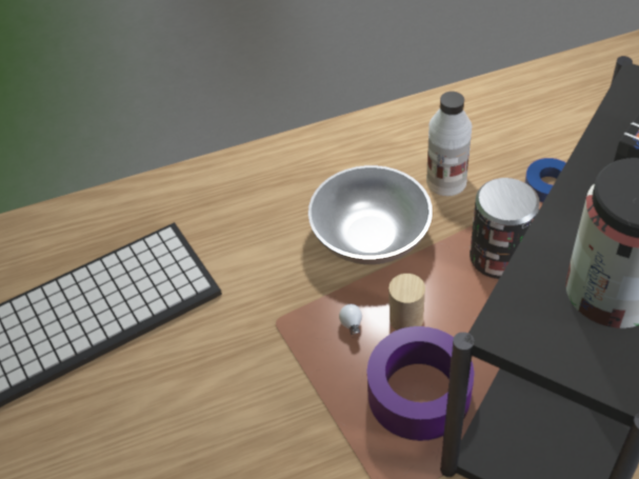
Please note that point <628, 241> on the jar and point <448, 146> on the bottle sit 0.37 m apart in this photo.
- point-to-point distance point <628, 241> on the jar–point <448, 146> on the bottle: 0.37 m
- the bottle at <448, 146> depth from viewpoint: 0.873 m
